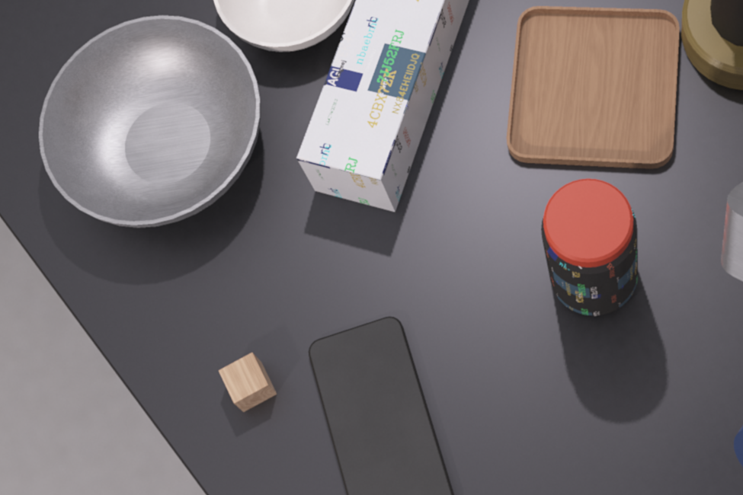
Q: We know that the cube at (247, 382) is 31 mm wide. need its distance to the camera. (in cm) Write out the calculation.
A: Real size = 3.1 cm (given)
Edges: (229, 392), (265, 372)
Size in pixels = √((265 − 229)² + (392 − 372)²) = 41 px
Focal length ≈ 1490 px
Depth = focal length × real size / size in pixels = 1490 × 3.1 / 41 = 112.7 cm
